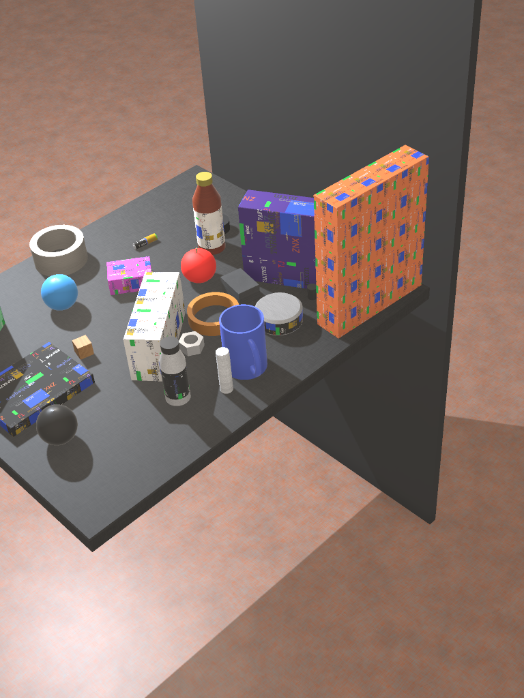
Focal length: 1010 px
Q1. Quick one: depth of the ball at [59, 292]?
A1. 6 feet

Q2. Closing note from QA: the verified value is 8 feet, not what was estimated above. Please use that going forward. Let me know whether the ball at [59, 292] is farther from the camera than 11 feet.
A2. No

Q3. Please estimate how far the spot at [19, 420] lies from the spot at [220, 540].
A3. 4 feet

